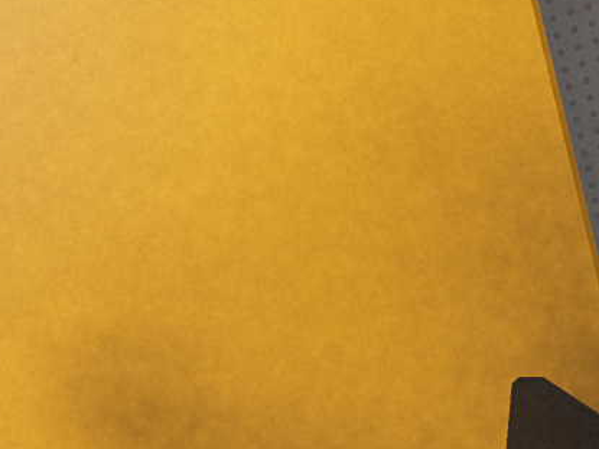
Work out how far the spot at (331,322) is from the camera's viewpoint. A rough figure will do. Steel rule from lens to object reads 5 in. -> 5 in
